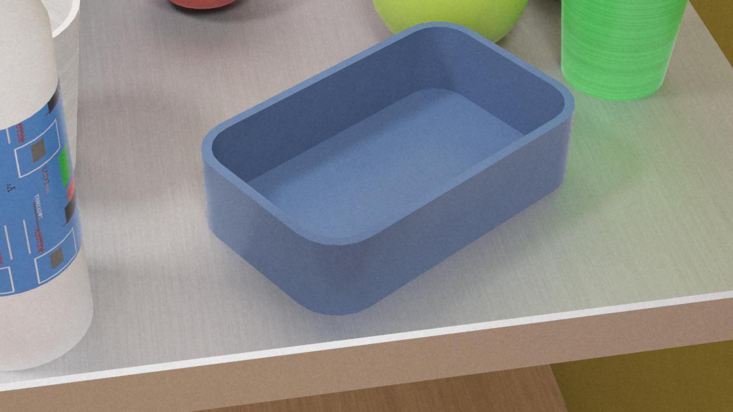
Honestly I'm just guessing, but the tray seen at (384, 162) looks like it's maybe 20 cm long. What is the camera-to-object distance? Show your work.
True size ≈ 15.9 cm
Endpoints: (236, 252), (531, 65)
Size in pixels = √((531 − 236)² + (252 − 65)²) = 349 px
Focal length ≈ 1470 px
Distance from the camera = focal length × true size ÷ size in pixels = 1470 × 15.9 ÷ 349 = 67.0 cm
